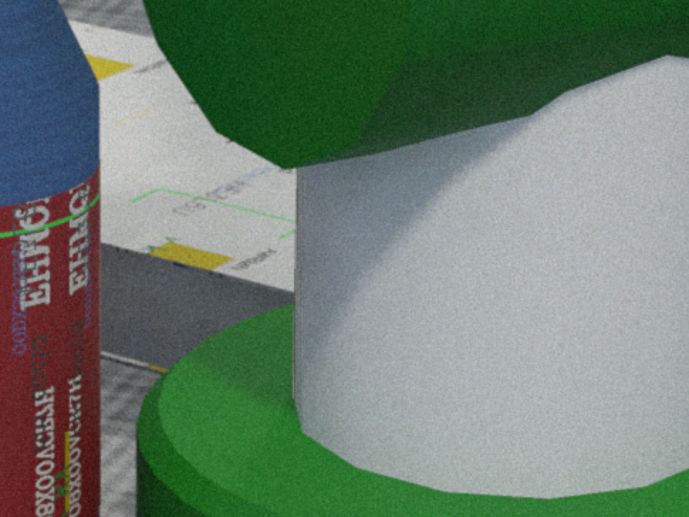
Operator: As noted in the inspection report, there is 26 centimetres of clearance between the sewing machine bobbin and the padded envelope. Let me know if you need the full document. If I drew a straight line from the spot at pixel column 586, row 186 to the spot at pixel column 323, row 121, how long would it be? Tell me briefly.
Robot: Somewhere around 4.8 centimetres.
